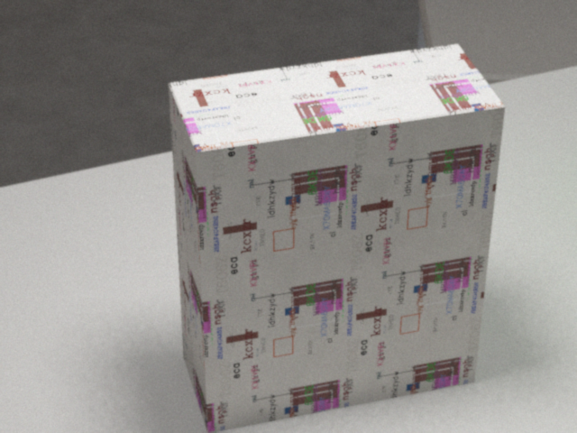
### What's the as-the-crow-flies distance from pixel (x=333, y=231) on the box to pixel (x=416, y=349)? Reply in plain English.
That's roughly 104 mm.

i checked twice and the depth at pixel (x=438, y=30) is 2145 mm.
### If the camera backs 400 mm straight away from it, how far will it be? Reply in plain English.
It works out to 2545 mm.

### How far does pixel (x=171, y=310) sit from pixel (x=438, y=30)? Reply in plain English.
It comes to 1373 mm.

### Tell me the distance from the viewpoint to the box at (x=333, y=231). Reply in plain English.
It's 706 mm away.

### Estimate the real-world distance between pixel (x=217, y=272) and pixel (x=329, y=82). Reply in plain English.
111 mm

